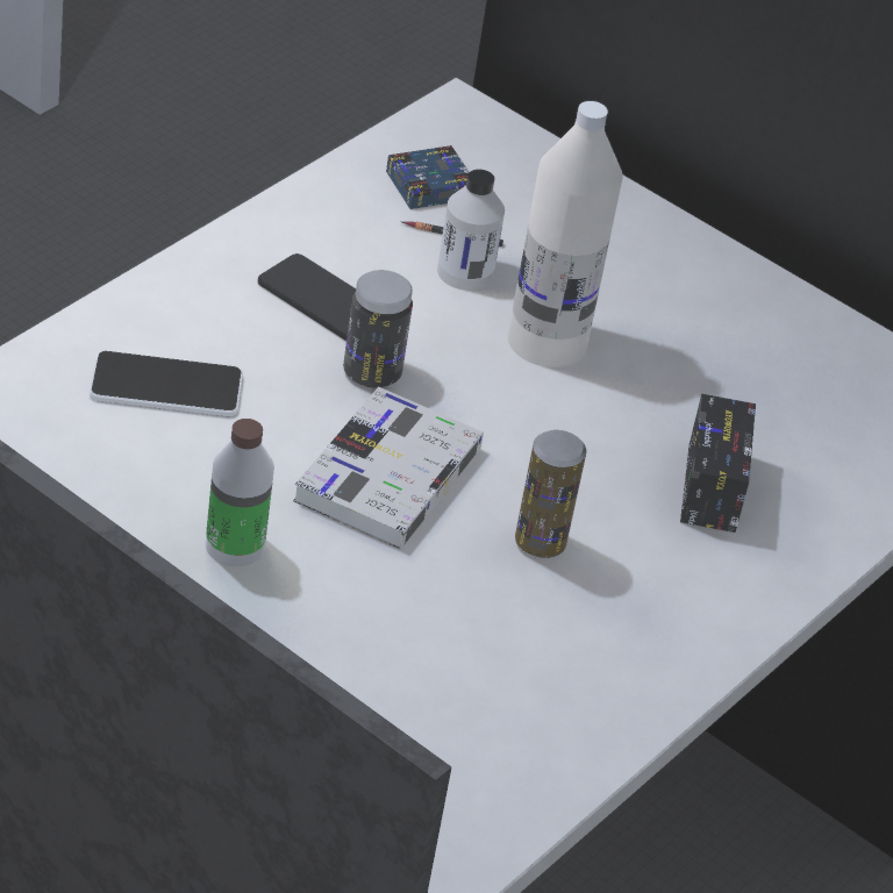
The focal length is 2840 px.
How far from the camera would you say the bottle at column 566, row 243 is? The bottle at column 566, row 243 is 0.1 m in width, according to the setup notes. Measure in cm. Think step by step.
Real size = 10.0 cm (from the question)
Opposite edges: (528, 225), (609, 242)
Size in the image = sqrt((609 - 528)^2 + (242 - 225)^2) = 83 px
Depth = focal length * real size / size in the image = 2840 * 10.0 / 83 = 342.2 cm
